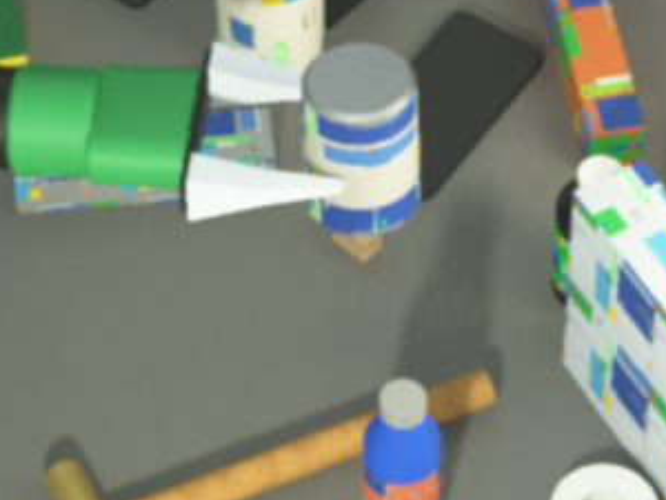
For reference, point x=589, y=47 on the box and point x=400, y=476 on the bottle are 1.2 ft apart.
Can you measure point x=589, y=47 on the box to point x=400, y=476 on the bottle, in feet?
1.2
